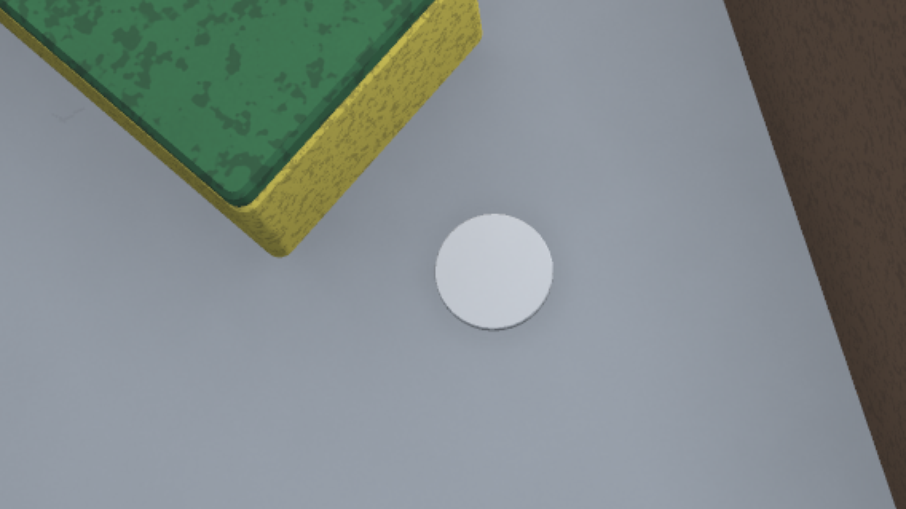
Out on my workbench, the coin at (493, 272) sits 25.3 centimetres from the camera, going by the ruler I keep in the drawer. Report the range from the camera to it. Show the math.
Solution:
Depth: about 25.3 cm (from the question)
Answer: 25.3 cm
